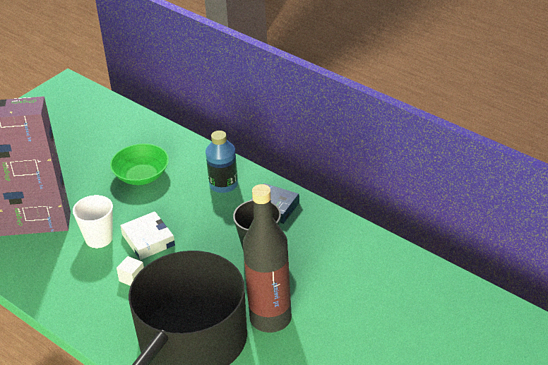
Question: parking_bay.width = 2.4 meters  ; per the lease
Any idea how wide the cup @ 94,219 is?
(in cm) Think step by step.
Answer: Distance from the camera ~ 207.1 cm
Edge pixels: (77, 221), (112, 221)
Size in the image = 112 - 77 = 35 px
Focal length ~ 1080 px
True size = distance from the camera * size in the image / focal length = 207.1 * 35 / 1080 = 6.7 cm
